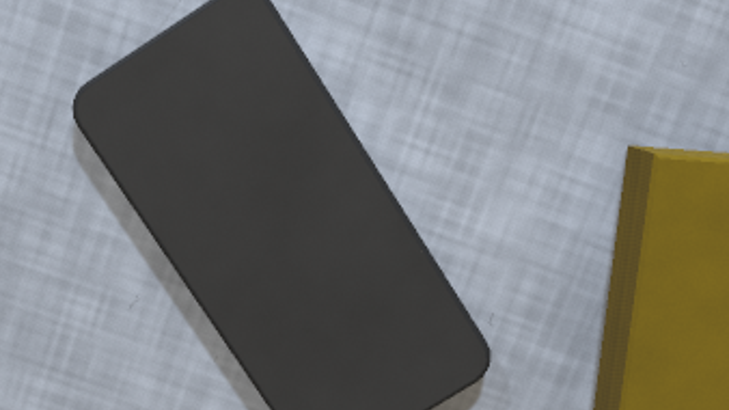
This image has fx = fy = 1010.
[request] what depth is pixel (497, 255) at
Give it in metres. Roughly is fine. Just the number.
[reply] 0.35
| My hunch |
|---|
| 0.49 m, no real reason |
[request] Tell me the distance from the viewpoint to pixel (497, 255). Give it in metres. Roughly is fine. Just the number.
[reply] 0.35
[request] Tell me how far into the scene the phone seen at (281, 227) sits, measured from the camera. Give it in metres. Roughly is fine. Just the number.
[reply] 0.34
